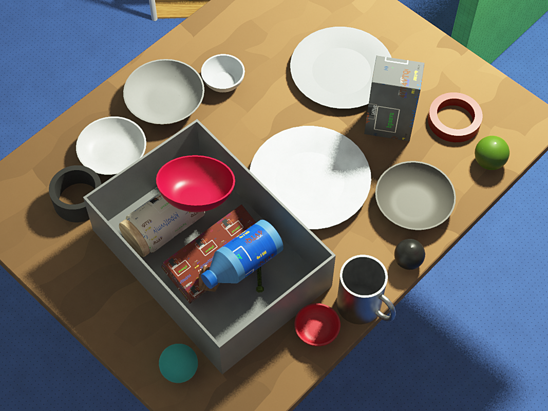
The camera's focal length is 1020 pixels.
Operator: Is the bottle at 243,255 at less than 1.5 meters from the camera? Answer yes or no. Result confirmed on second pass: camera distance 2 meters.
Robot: no
